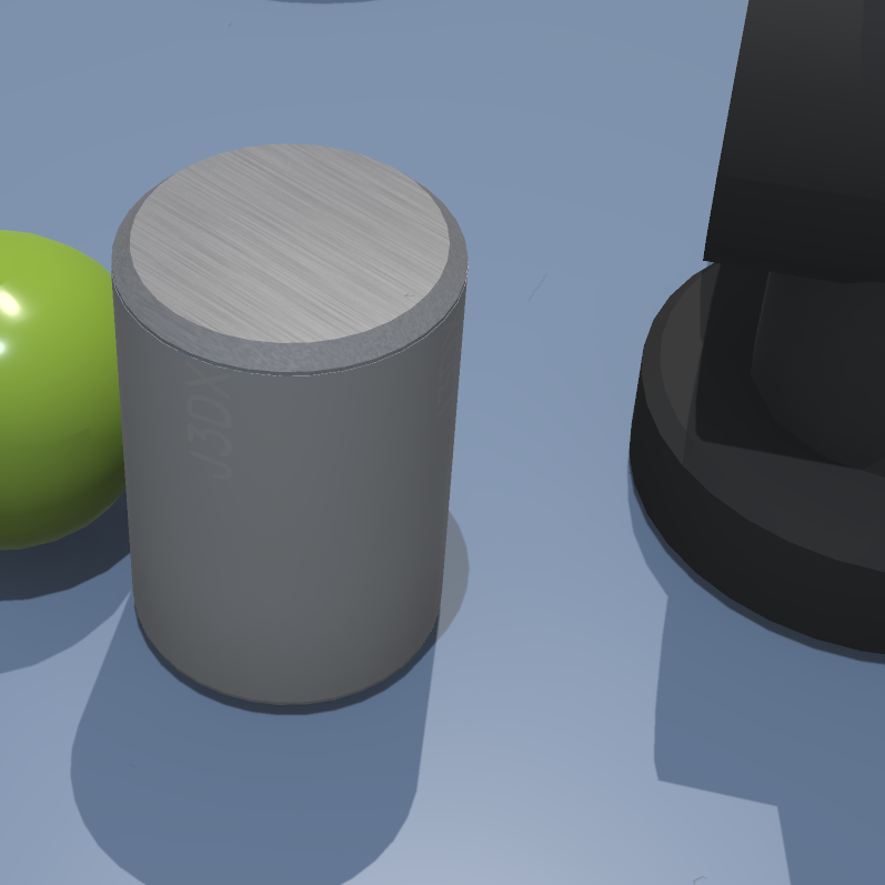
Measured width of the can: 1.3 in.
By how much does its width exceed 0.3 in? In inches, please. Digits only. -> 1
